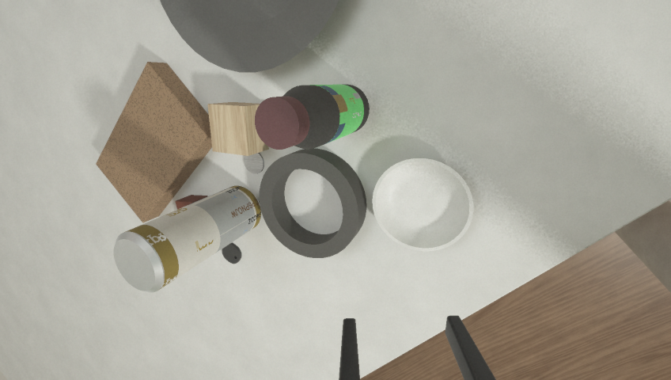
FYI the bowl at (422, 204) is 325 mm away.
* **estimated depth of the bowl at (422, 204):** 325 mm
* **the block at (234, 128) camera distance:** 346 mm
